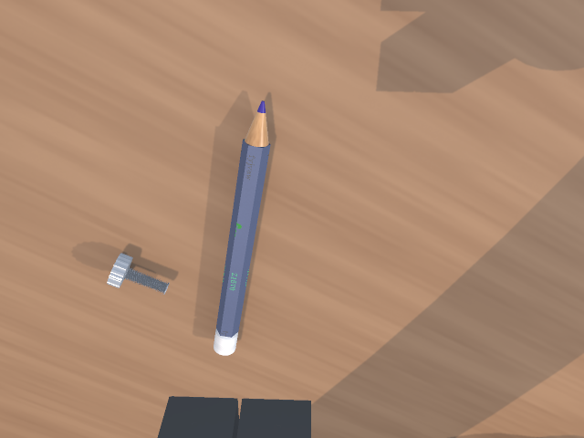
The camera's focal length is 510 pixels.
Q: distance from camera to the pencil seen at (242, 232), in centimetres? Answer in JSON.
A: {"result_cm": 20.7}
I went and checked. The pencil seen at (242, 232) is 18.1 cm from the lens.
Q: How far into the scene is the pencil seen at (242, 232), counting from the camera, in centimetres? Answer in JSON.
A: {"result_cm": 18.1}
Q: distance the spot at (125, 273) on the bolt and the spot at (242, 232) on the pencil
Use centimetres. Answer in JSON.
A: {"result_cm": 4.9}
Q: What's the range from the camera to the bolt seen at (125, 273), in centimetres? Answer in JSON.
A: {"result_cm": 19.3}
